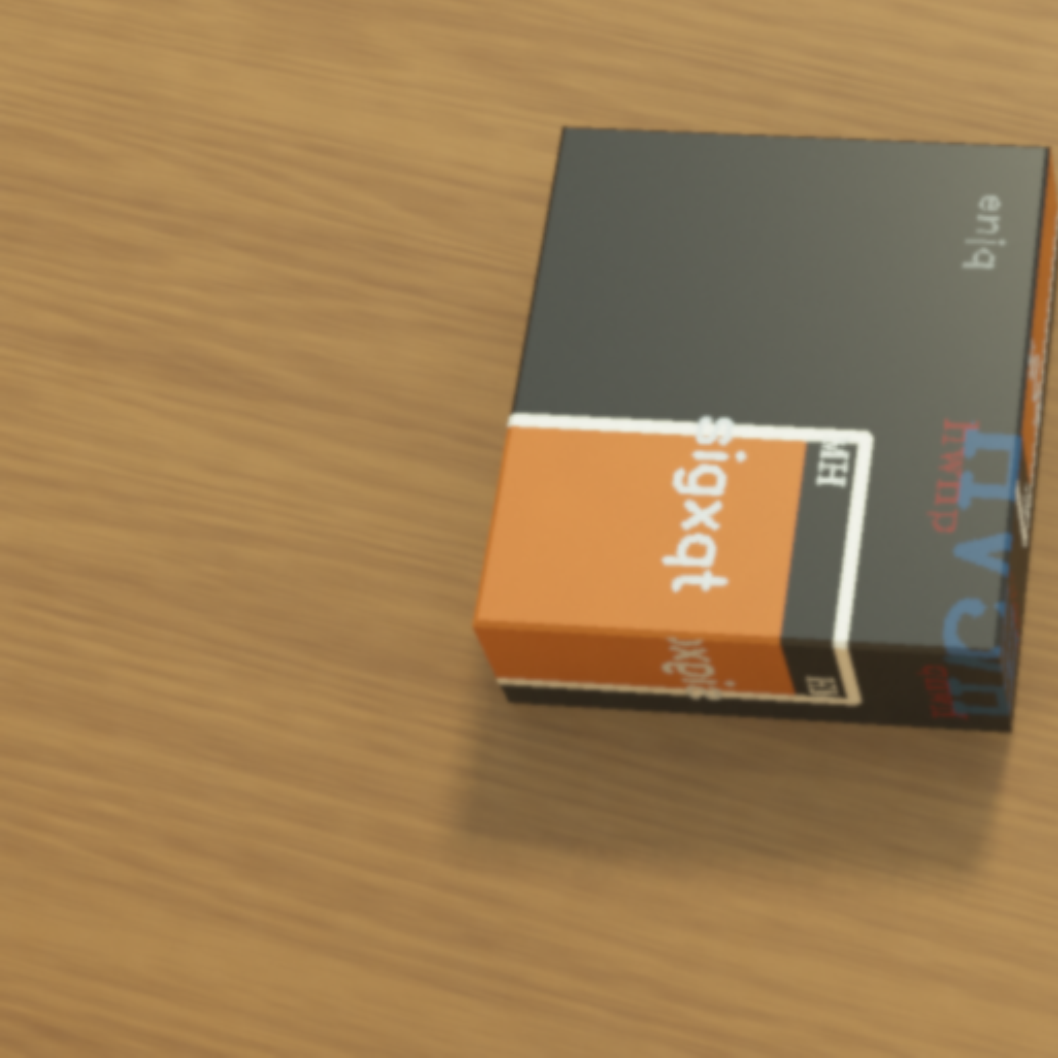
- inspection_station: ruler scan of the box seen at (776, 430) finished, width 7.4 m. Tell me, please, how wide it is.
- I think there's been a mix-up: it looks like 7.4 centimetres, not 7.4 m.
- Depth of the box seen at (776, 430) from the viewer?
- 50.3 centimetres.
